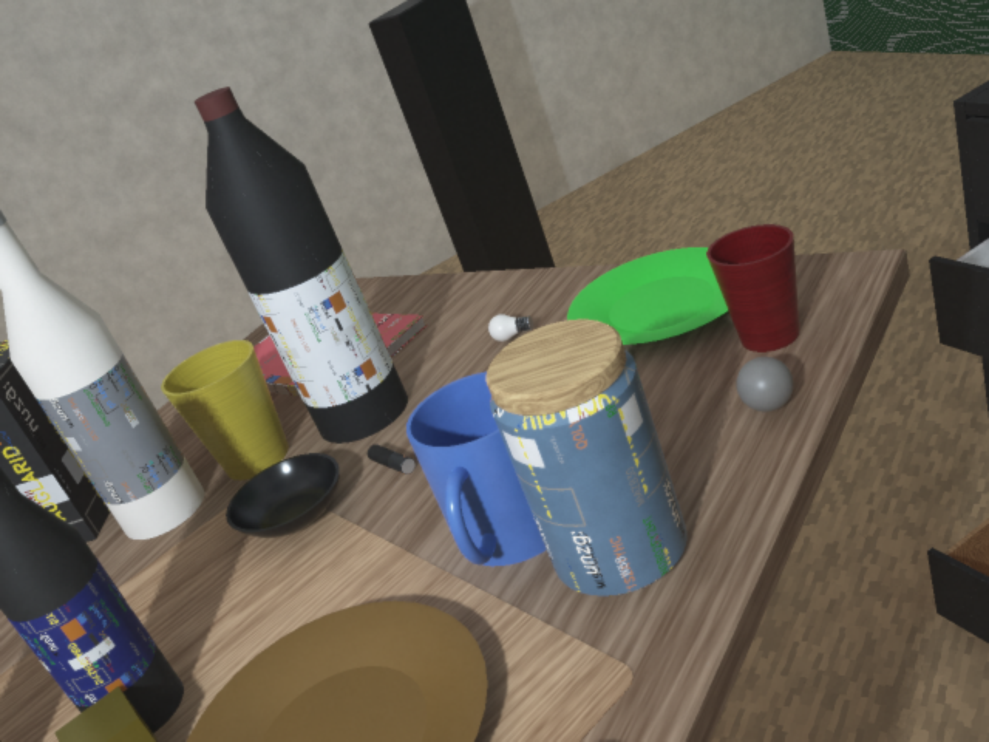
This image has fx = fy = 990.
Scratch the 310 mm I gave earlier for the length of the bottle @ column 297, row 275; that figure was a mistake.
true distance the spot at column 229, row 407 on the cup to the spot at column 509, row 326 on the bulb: 267 mm.
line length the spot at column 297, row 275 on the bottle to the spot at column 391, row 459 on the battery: 168 mm.
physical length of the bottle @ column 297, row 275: 315 mm.
